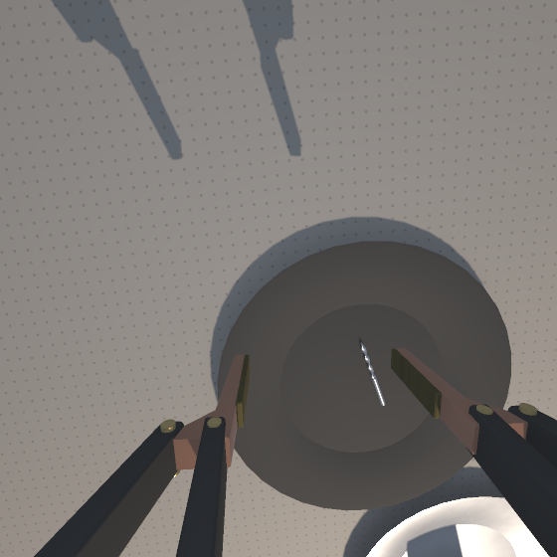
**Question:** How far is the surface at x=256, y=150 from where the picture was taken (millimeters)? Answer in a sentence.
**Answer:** That's 219 millimetres.

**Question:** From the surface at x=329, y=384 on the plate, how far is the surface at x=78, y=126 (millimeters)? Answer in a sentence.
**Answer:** It's about 296 millimetres.

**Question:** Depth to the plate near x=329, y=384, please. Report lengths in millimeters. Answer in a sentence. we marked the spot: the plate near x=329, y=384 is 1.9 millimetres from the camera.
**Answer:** That 1.9 millimetres doesn't fit this picture. I'd estimate 257 millimetres.

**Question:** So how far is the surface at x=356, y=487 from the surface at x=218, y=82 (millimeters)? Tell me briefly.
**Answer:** Around 378 millimetres.

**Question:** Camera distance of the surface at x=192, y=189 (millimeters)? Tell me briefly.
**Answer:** Close to 223 millimetres.

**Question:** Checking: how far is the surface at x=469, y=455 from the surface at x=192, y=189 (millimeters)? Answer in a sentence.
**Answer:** It's about 351 millimetres.

